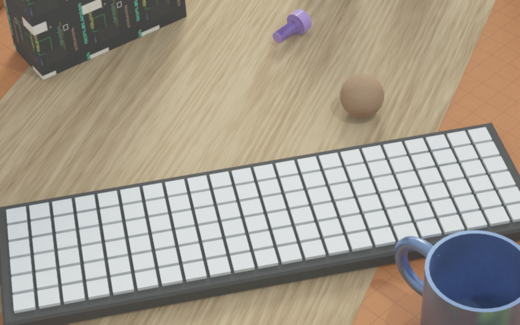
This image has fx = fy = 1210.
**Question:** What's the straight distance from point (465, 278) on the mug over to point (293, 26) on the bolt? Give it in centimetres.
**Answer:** 36

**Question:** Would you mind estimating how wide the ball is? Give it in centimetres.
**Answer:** 3.9

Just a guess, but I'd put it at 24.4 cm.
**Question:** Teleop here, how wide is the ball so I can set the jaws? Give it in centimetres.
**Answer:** 3.9

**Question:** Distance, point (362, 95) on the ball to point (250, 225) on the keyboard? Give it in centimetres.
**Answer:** 17.1

